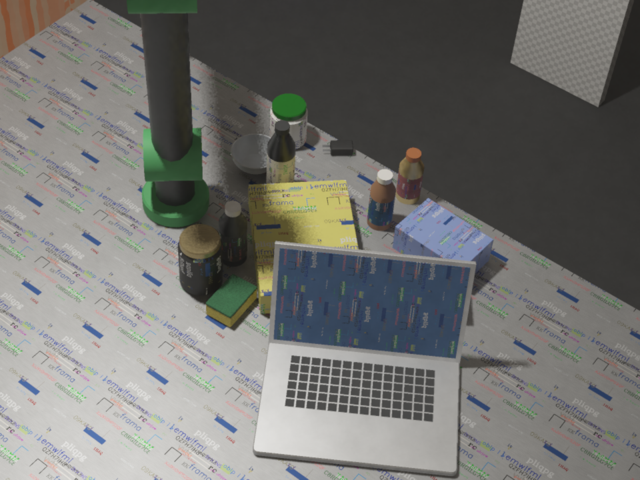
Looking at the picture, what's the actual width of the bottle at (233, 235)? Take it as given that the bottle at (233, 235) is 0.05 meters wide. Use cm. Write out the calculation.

True size ≈ 5.0 cm (as stated)
No estimate is needed, so the answer is 5.0 cm.
